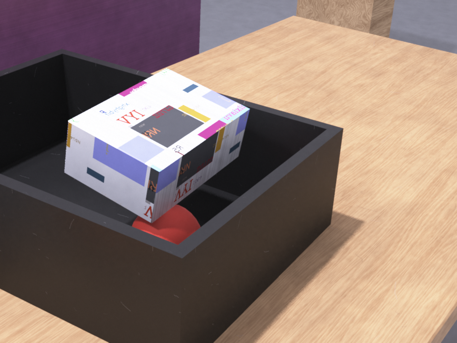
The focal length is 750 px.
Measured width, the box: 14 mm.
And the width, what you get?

Roughly 14 cm. The 14 mm figure must have the wrong number or unit.

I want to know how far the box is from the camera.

Maybe 70 cm.

